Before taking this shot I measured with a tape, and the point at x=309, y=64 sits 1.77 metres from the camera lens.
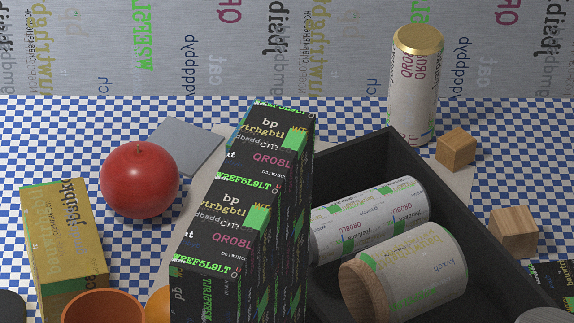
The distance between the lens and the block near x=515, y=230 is 1.38 metres.
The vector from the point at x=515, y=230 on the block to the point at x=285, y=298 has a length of 0.28 metres.
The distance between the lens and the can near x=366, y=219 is 1.33 metres.
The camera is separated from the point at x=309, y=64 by 1.77 metres.
